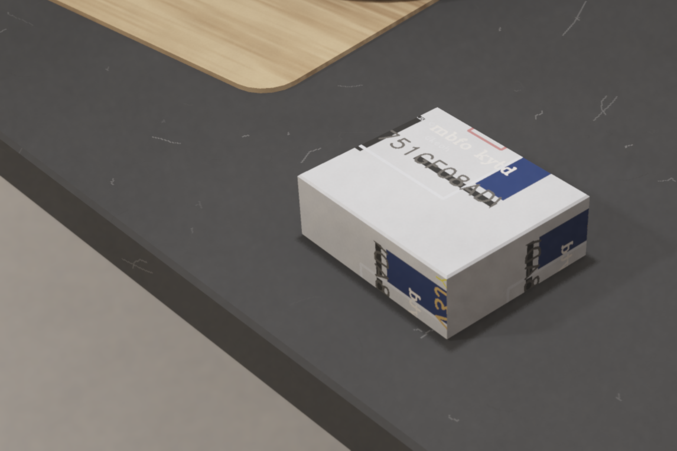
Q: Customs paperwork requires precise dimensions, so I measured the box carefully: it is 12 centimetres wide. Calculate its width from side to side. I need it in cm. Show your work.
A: Actual size: about 12.0 cm (given)
There's nothing to calculate: the width is 12.0 cm.
